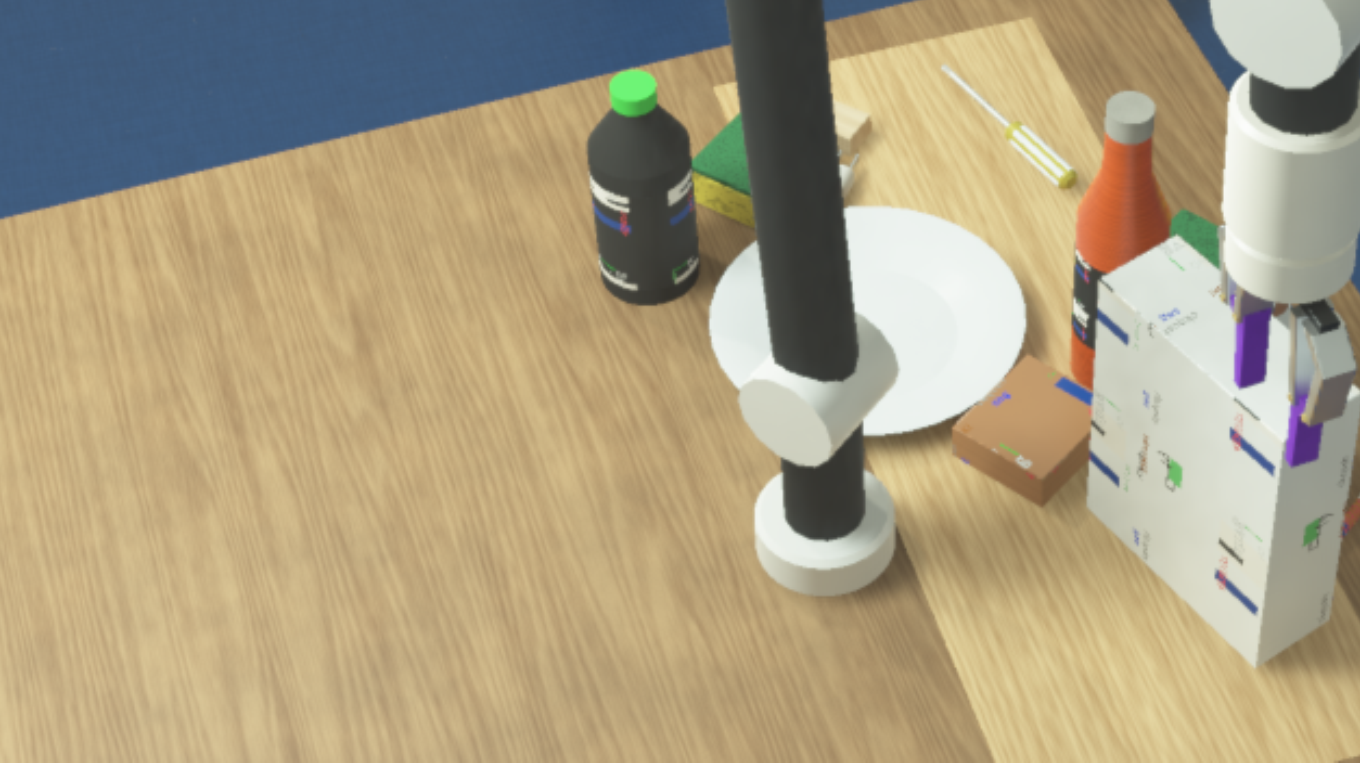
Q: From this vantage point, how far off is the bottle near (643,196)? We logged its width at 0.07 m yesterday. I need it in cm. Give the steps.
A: True size = 7.0 cm (from the question)
Endpoints: (593, 192), (692, 182)
Size in pixels = √((692 − 593)² + (192 − 182)²) = 100 px
Focal length ≈ 3000 px
Depth = focal length × true size ÷ size in pixels = 3000 × 7.0 ÷ 100 = 210.0 cm
